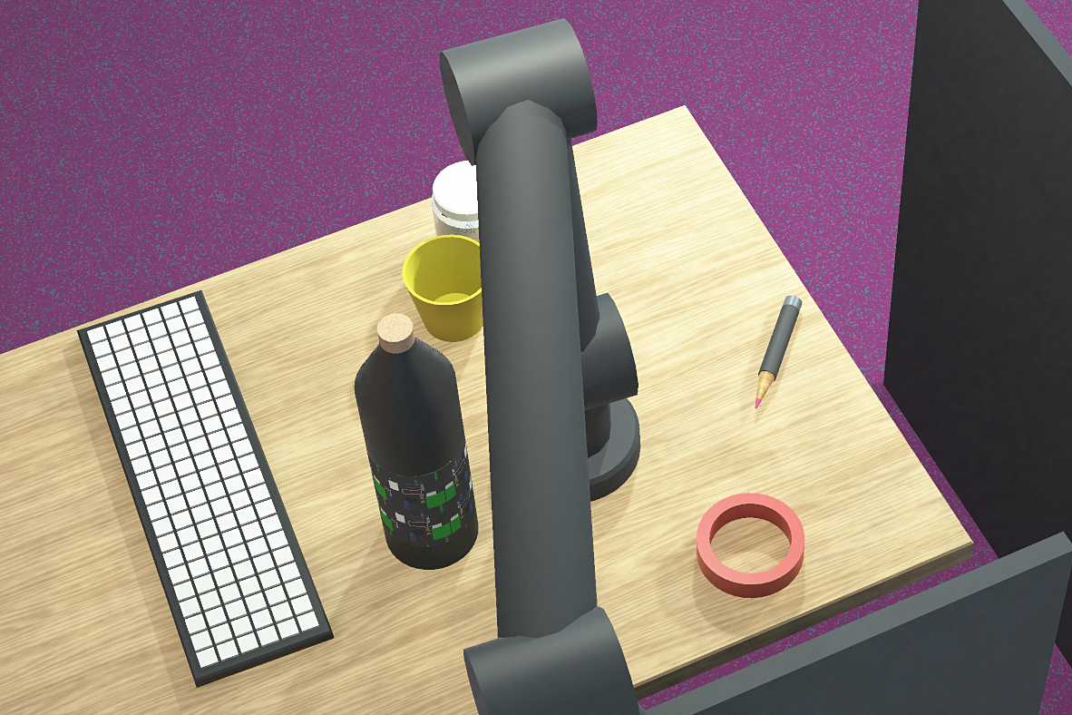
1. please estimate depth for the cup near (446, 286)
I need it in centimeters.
236 centimetres
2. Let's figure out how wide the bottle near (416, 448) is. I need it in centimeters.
9 centimetres
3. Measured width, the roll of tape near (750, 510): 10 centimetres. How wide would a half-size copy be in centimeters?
5 centimetres
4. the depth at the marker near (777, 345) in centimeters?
234 centimetres
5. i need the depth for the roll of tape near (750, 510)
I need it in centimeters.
223 centimetres
